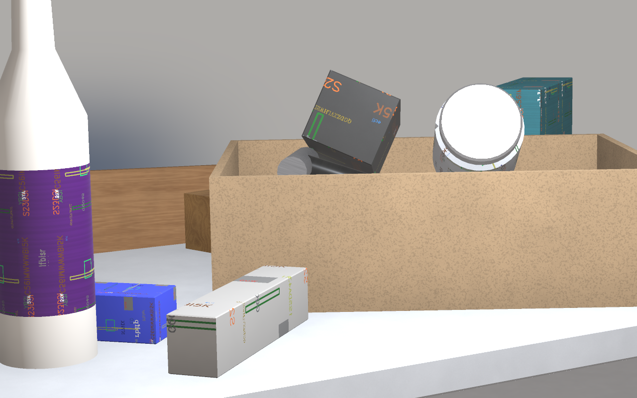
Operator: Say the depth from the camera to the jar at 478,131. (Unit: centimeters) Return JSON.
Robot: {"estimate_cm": 128}
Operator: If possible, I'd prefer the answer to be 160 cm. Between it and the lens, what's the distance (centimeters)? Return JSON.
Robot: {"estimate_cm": 128}
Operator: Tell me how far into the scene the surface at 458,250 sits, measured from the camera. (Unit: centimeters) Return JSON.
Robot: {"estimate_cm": 118}
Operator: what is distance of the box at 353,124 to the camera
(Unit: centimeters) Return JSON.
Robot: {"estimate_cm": 123}
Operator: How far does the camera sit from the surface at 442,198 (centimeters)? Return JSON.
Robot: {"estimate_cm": 118}
